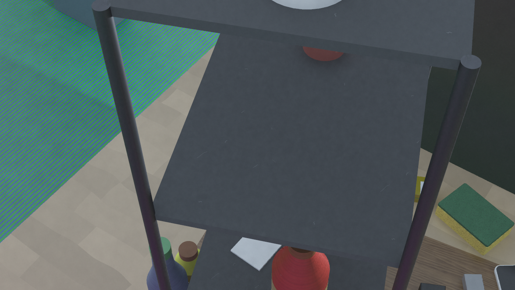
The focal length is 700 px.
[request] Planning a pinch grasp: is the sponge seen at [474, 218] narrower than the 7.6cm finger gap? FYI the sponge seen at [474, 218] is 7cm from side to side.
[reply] Yes.
